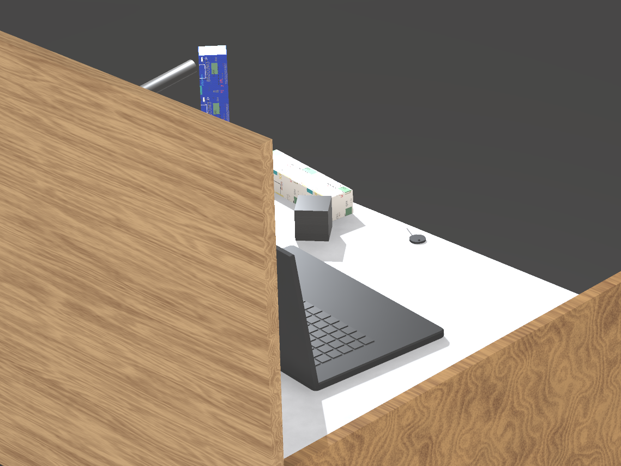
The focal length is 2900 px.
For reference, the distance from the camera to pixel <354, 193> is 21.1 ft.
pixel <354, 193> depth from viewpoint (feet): 21.1
